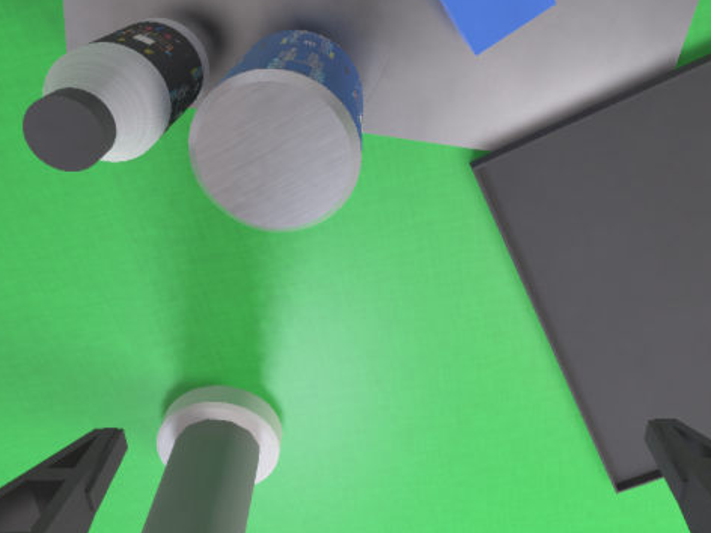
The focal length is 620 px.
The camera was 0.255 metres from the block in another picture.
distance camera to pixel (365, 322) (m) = 0.44
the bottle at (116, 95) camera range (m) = 0.255
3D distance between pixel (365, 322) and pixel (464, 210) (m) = 0.108
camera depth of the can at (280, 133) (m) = 0.26
